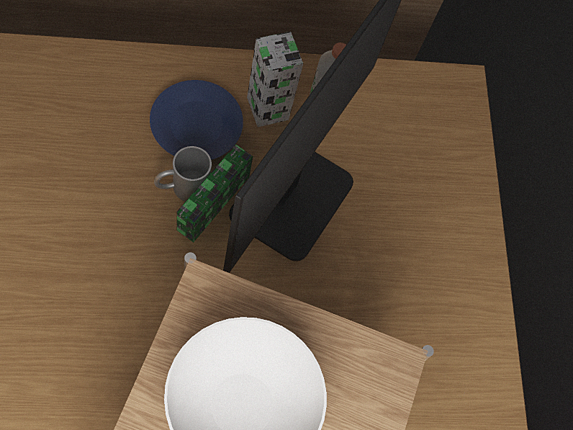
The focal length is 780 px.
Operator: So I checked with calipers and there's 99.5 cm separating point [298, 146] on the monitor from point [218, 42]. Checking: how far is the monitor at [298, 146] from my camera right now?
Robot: 106.4 cm
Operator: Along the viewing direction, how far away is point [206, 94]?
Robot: 141.2 cm
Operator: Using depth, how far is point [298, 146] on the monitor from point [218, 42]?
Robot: 99.5 cm
